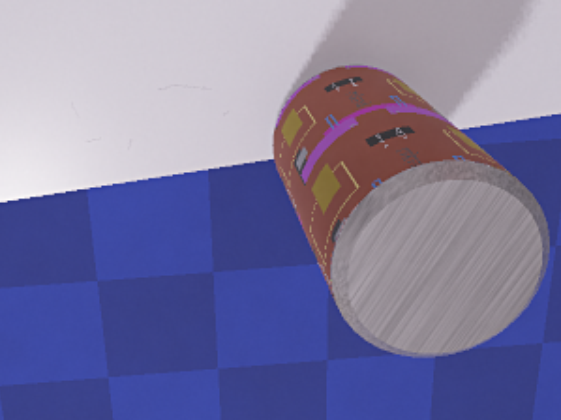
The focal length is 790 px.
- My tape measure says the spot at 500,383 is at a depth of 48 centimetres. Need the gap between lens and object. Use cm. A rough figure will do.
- 48 centimetres.
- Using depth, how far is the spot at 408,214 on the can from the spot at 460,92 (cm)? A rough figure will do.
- ~16 centimetres.
